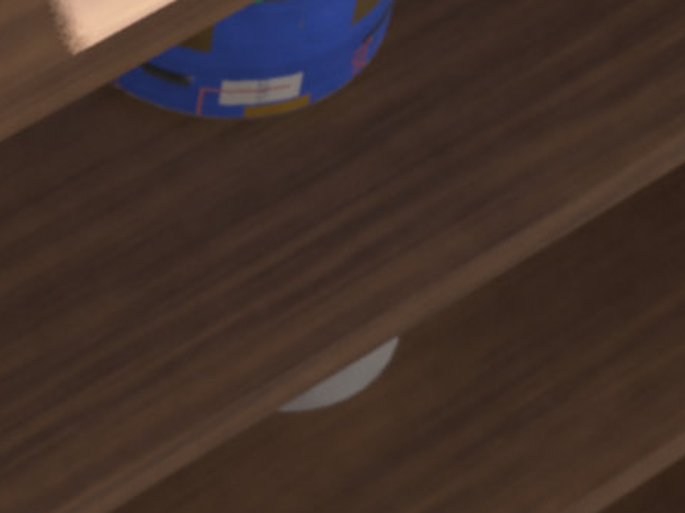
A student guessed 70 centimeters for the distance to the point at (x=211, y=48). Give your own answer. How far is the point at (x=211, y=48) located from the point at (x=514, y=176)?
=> Roughly 7.1 centimeters.
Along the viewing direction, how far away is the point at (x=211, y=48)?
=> Roughly 84.6 centimeters.
